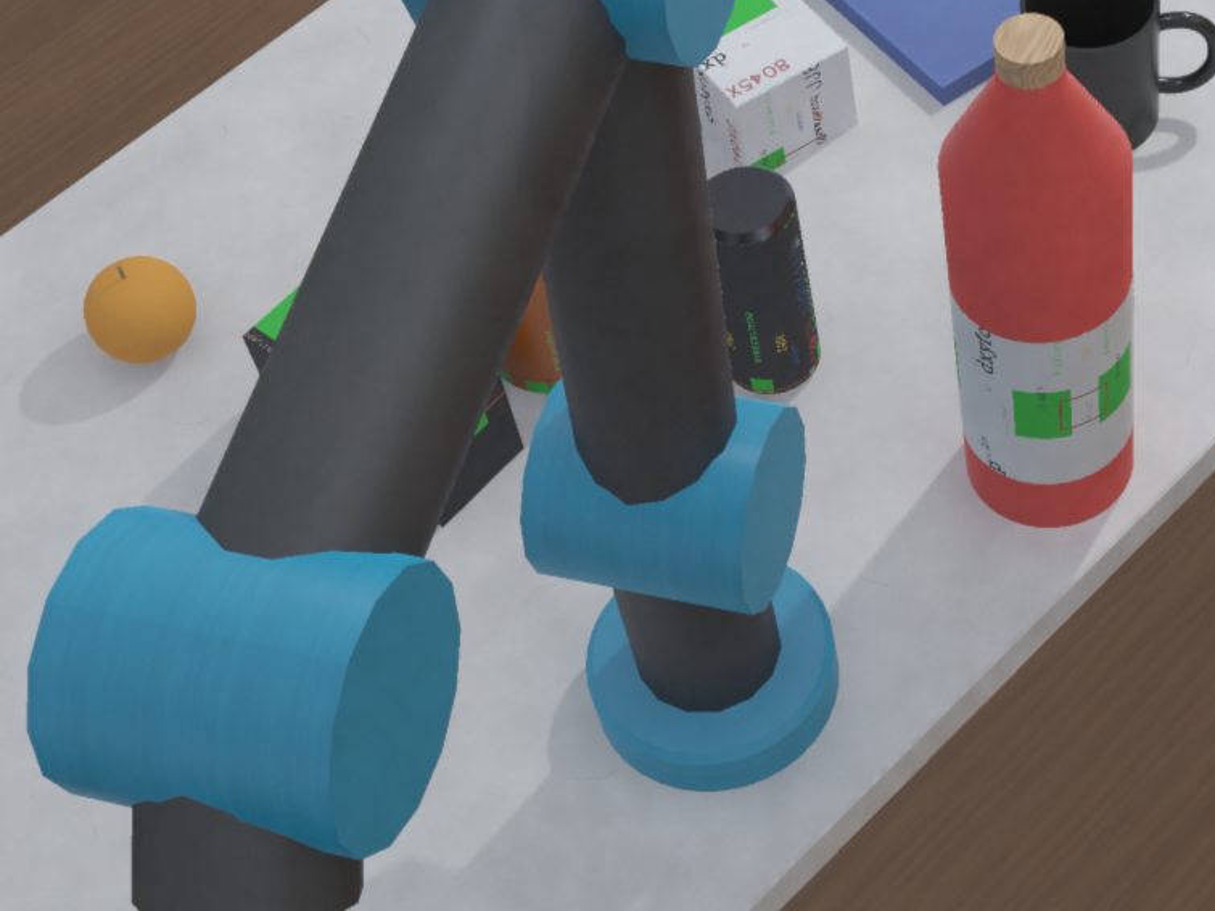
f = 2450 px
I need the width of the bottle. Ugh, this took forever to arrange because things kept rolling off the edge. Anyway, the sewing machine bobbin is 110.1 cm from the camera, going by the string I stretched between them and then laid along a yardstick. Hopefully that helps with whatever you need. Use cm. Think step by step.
Depth ≈ 113.0 cm
Edge pixels: (949, 271), (1132, 269)
Apparent span = √((1132 − 949)² + (271 − 269)²) = 183 px
Physical span = depth × apparent span ÷ focal length = 113.0 × 183 ÷ 2450 = 8.4 cm
